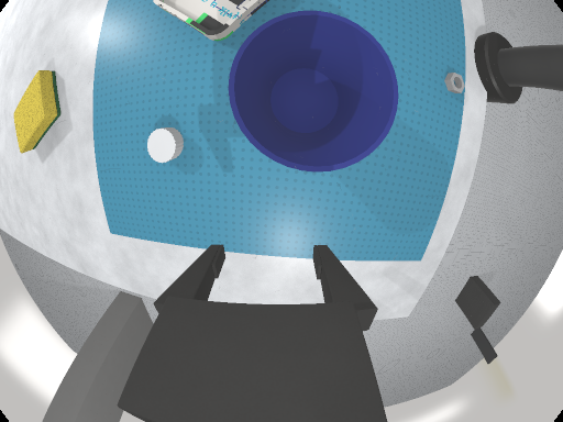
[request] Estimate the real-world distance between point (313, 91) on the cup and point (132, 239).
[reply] About 26 cm.
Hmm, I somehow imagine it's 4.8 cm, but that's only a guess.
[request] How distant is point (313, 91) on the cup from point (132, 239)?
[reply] About 26 cm.
